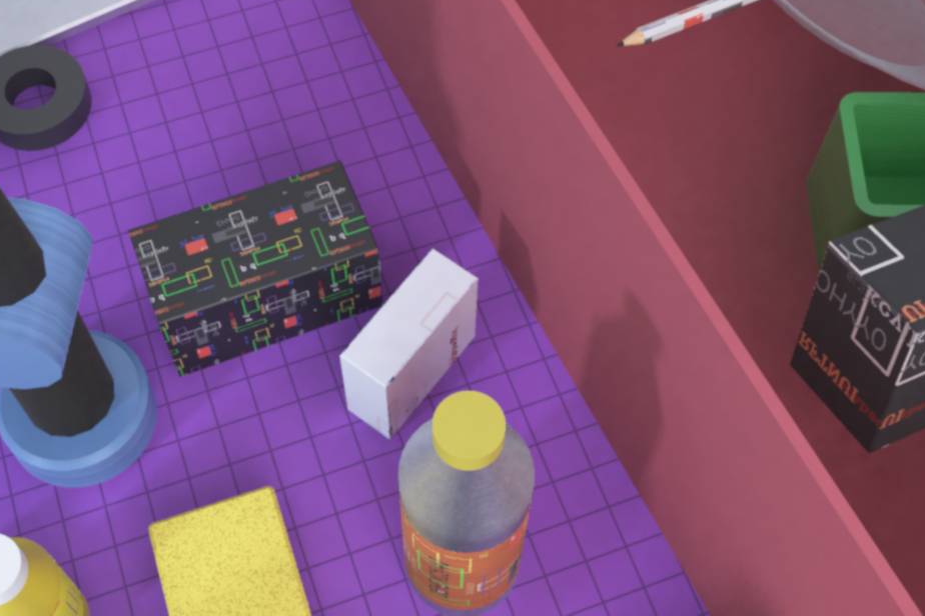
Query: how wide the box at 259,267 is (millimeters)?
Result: ~122 mm
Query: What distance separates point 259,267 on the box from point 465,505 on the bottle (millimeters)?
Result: ~210 mm
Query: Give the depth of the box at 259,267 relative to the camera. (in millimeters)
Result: ~736 mm
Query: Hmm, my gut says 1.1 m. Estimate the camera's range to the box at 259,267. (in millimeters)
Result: ~736 mm
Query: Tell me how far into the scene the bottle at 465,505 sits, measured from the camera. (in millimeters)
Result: ~585 mm
